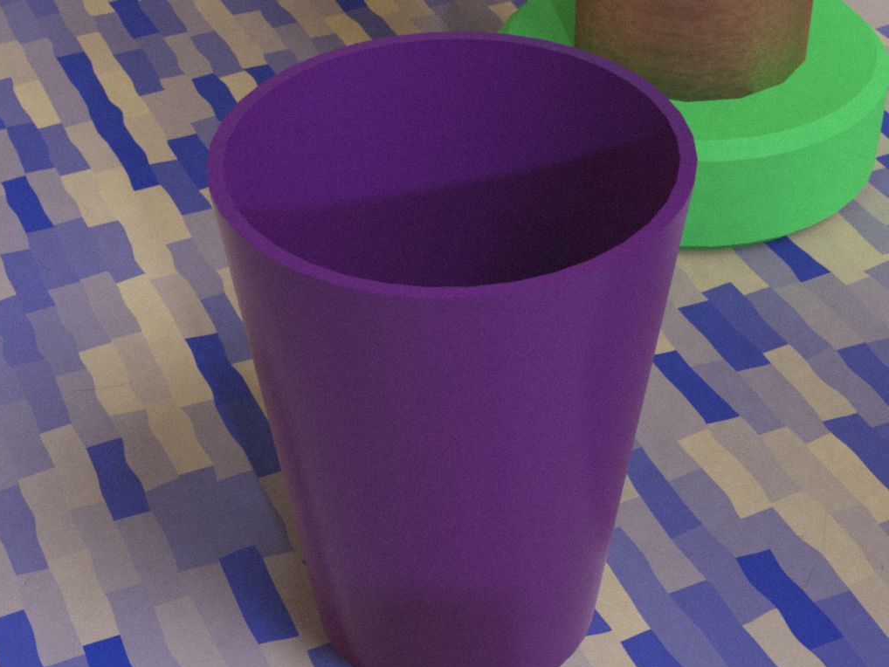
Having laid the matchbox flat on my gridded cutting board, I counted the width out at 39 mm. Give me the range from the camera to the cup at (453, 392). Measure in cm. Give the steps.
Physical size ≈ 7.6 cm
Edge pixels: (240, 311), (642, 405)
Apparent size = √((642 - 240)² + (405 - 311)²) = 413 px
Focal length ≈ 1760 px
Depth = focal length · physical size / apparent size = 1760 · 7.6 / 413 = 32.4 cm
